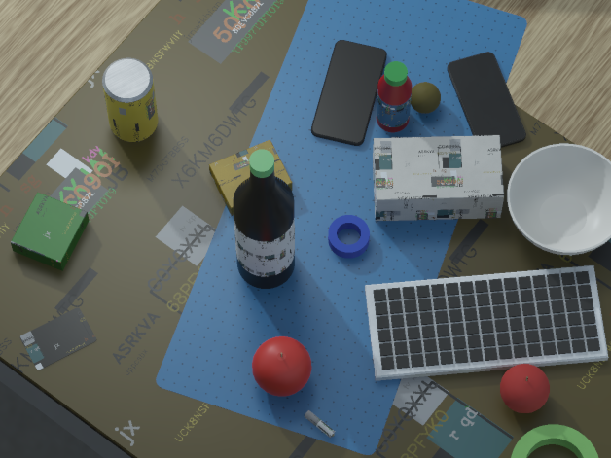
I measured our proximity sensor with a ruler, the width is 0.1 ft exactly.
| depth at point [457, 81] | 10.2 ft |
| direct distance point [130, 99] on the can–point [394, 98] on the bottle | 1.1 ft |
